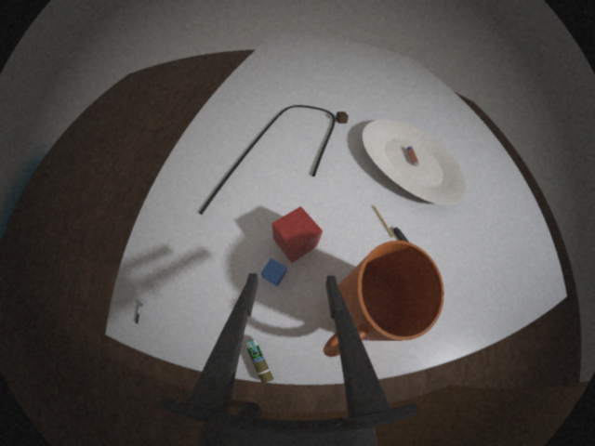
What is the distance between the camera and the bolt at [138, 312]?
approx. 19.5 cm
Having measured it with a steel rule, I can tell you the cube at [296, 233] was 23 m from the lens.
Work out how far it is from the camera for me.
I think there's been a mix-up: it looks like 23 cm, not 23 m.
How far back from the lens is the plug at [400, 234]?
approx. 28 cm
